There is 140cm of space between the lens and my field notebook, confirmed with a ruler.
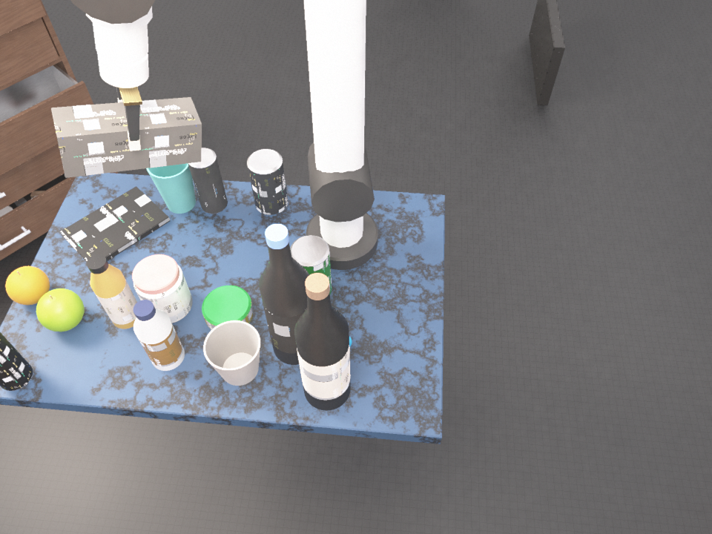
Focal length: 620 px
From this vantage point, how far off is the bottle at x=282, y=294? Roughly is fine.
88cm
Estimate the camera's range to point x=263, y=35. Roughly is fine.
272cm
